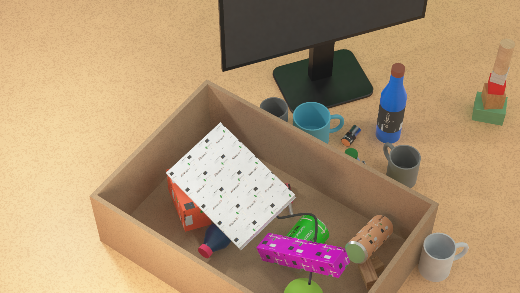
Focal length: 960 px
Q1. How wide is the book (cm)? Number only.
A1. 16

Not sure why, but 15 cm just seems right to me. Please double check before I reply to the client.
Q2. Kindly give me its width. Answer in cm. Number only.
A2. 16

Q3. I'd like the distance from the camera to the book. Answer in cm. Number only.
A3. 203

